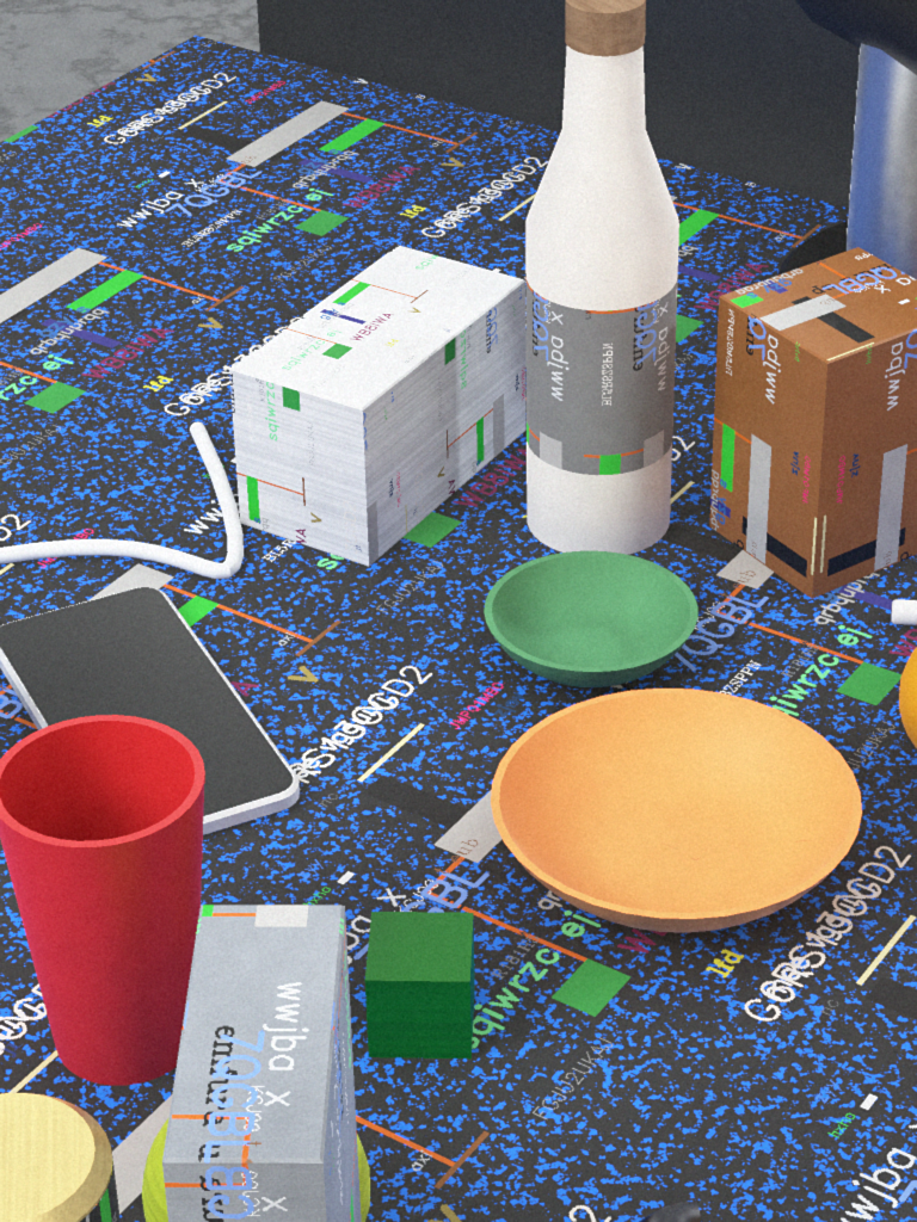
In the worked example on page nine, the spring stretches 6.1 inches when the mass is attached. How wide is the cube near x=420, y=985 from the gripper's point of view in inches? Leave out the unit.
1.4
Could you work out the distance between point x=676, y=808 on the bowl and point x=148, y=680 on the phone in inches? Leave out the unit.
8.3
